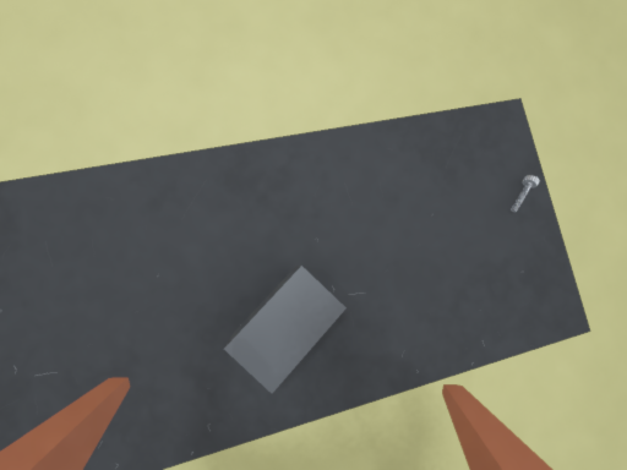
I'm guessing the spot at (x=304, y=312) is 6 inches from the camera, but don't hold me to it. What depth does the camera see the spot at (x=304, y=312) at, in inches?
Approximately 7.3 inches.
